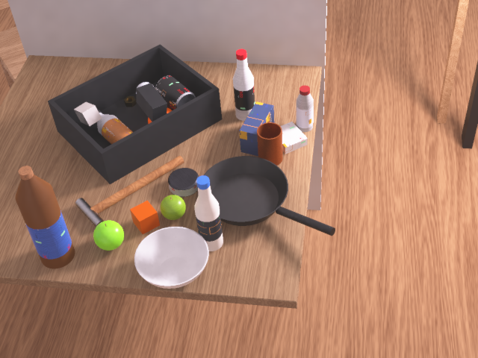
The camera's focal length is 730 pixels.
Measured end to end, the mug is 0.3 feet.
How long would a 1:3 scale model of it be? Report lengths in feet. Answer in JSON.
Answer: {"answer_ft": 0.1}
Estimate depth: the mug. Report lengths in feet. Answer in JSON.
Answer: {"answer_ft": 5.4}
